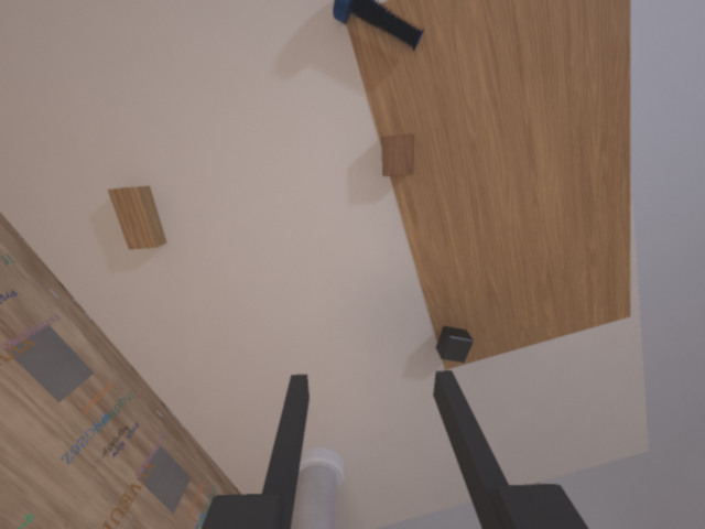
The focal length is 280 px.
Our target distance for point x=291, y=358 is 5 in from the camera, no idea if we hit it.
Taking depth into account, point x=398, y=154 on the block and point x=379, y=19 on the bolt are 5 in apart.
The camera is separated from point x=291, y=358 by 17 in.
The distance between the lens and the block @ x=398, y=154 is 12 in.
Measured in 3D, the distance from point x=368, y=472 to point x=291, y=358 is 11 in.
